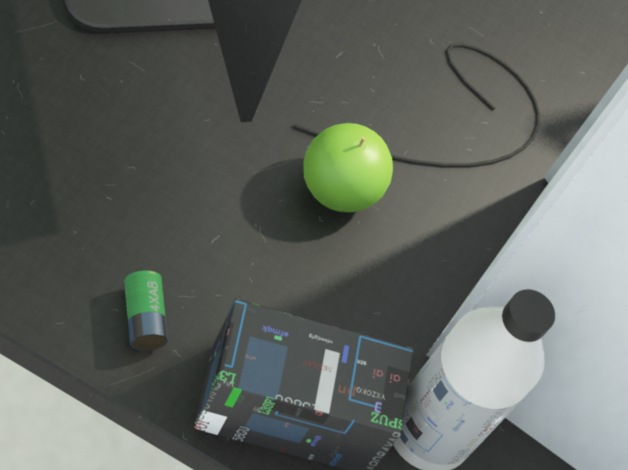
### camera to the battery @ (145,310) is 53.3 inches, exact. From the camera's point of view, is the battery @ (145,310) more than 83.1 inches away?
no

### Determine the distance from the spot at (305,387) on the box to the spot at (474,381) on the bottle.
5.8 inches

